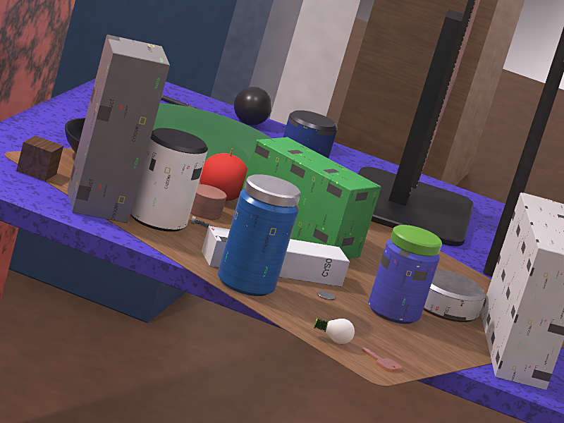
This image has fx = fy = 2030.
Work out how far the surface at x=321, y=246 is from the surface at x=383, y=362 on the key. approx 0.25 metres
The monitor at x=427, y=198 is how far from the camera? 2.87 metres.
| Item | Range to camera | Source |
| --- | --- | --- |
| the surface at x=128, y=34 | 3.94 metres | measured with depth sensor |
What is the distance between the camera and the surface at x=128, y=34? The answer is 3.94 metres.
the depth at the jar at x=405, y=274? The depth is 2.38 metres.
